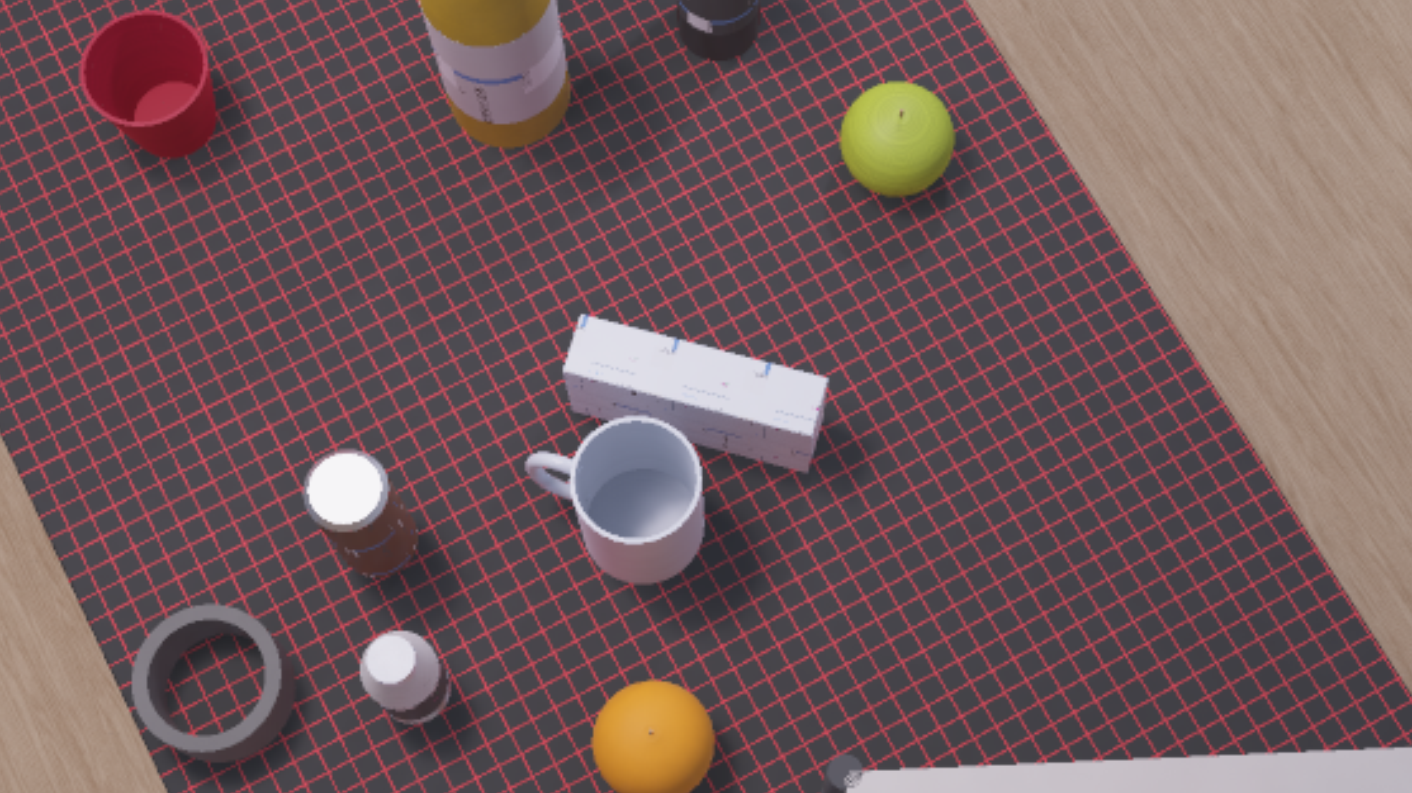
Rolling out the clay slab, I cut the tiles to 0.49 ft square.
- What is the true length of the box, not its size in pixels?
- ~0.6 ft
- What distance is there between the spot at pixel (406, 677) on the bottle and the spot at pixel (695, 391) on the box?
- ~0.9 ft
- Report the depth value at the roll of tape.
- ~4.6 ft
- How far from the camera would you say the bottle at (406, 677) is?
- ~4.3 ft
